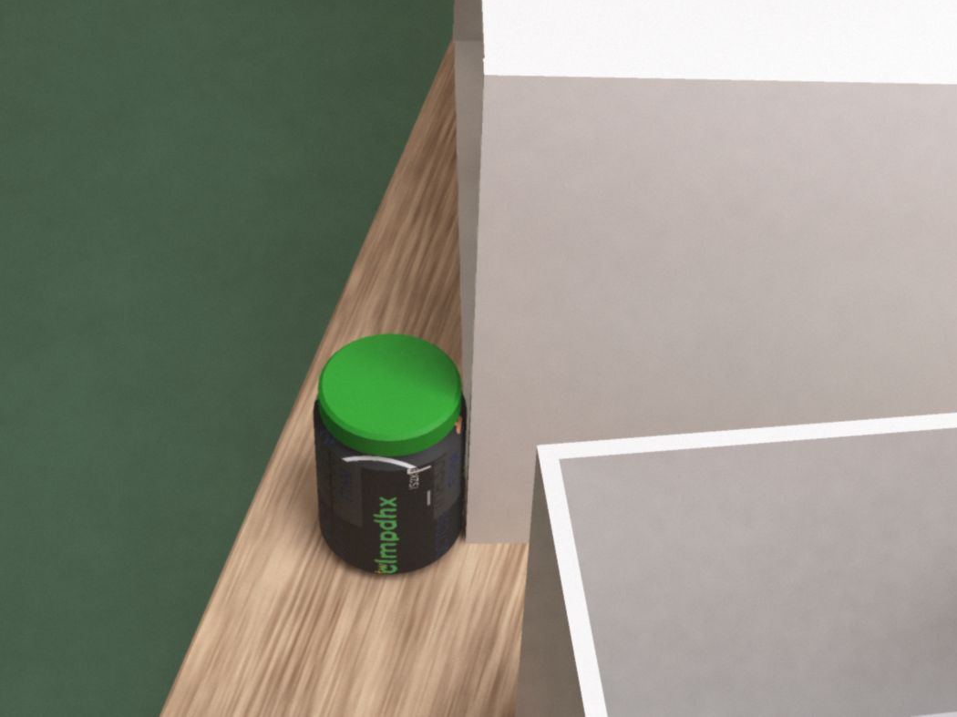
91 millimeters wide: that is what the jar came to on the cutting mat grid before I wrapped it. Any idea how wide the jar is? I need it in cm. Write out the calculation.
Actual size = 9.1 cm (from the question)
There's nothing to calculate: the width is 9.1 cm.
